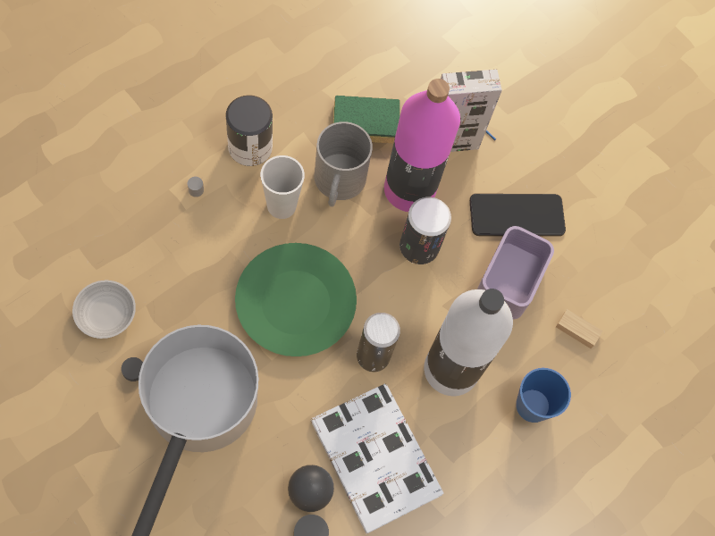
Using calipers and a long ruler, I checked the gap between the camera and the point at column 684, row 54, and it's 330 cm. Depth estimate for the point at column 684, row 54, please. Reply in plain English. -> In camera coordinates, the point at column 684, row 54 has a depth of 330 cm.
